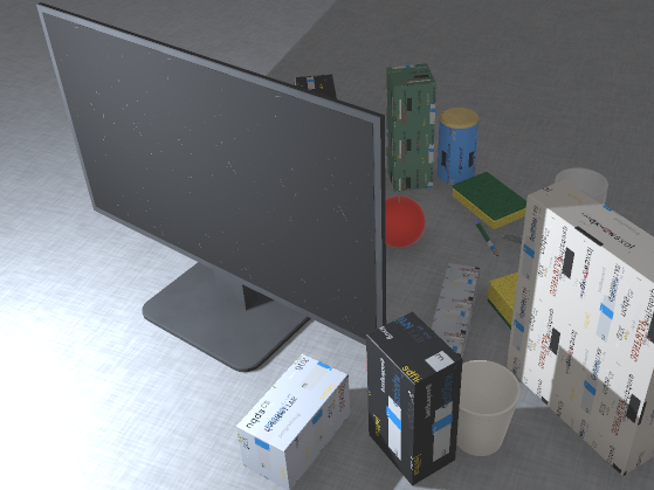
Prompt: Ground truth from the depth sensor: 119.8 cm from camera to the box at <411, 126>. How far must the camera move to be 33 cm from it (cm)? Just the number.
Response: 86.8

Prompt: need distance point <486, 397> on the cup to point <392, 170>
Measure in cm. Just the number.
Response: 45.7

